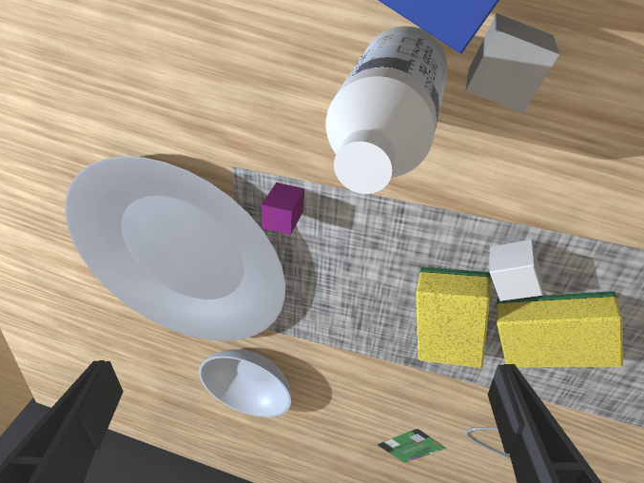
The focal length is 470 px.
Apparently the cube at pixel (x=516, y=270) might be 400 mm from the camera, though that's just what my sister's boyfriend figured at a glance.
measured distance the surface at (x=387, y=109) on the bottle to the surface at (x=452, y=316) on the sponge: 246 mm.
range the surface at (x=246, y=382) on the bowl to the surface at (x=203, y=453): 308 mm.
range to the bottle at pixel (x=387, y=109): 242 mm.
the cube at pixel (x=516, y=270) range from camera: 379 mm.
